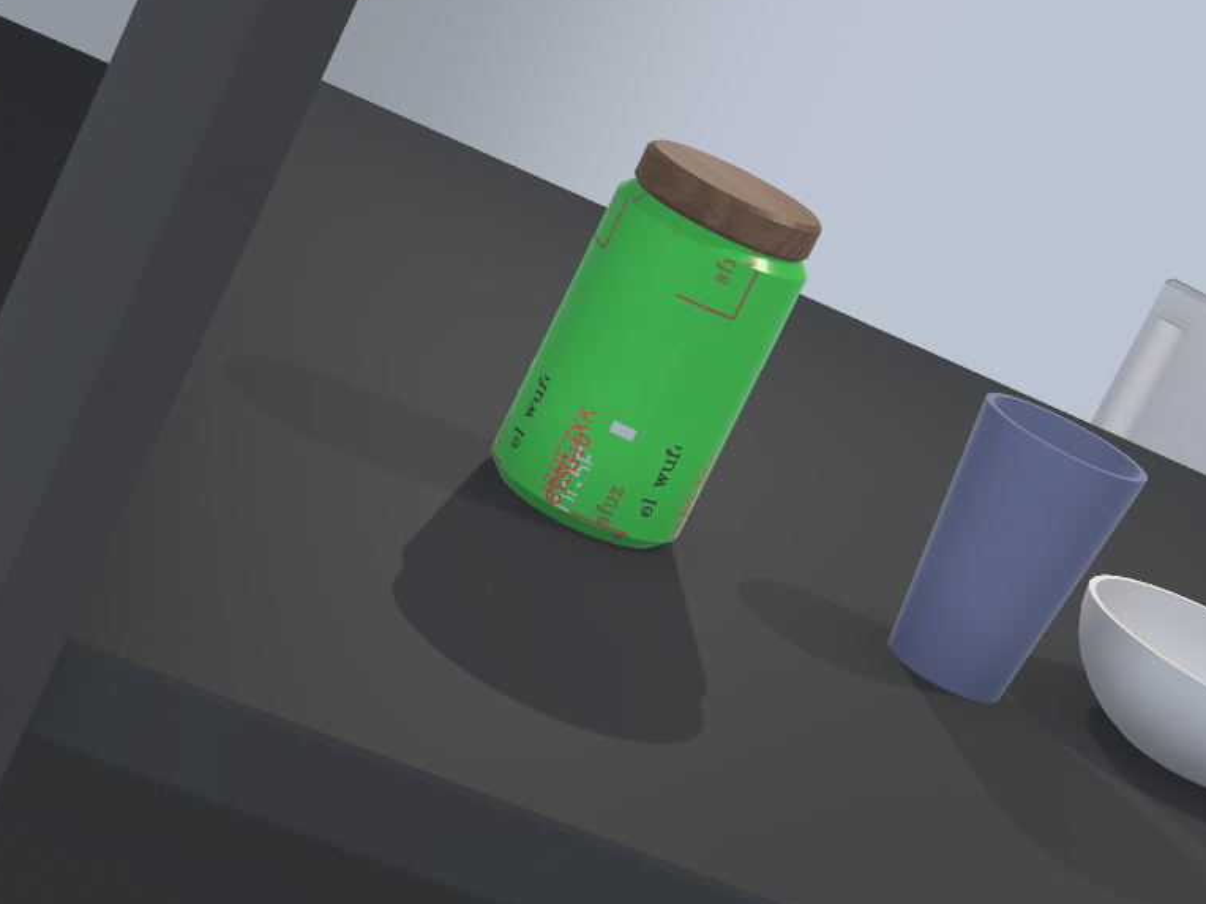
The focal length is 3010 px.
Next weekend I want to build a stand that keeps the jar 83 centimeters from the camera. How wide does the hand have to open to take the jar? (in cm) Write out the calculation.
Depth ≈ 109.2 cm
Opposite edges: (562, 301), (747, 393)
Size in pixels = √((747 - 562)² + (393 - 301)²) = 207 px
Actual size = depth × size in pixels / focal length = 109.2 × 207 / 3010 = 7.5 cm
